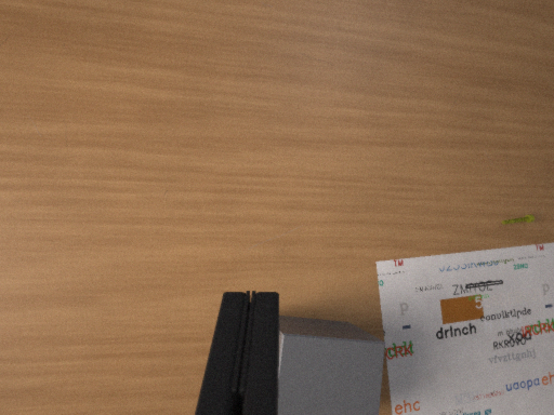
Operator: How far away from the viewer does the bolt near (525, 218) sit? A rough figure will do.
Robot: 10 inches
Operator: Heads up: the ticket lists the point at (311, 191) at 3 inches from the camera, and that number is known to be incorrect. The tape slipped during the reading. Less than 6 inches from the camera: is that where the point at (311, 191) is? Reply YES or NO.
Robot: NO
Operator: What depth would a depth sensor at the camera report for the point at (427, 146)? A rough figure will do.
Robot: 10 inches
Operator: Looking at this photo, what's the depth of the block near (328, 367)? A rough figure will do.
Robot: 7 inches
